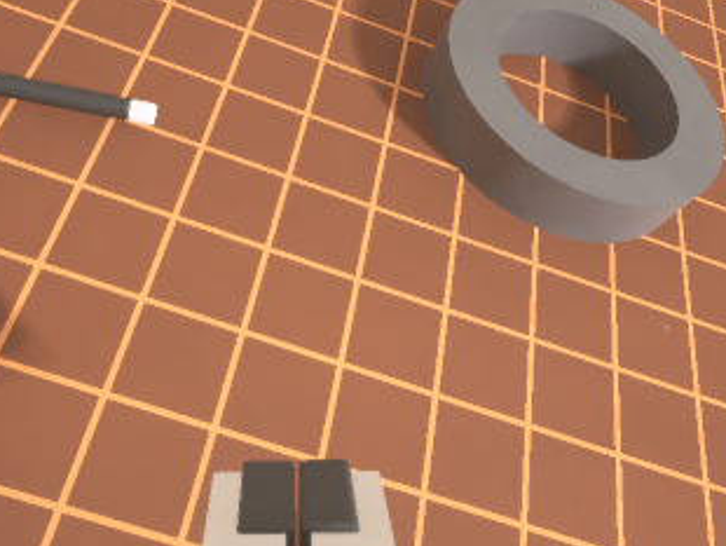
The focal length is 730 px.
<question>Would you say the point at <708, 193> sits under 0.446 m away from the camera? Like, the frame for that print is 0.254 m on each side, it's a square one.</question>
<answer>Yes</answer>
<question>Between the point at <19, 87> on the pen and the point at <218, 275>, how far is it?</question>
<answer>0.086 m</answer>
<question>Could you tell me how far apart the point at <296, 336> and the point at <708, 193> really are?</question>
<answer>0.195 m</answer>
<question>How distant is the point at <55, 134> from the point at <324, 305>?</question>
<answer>0.101 m</answer>
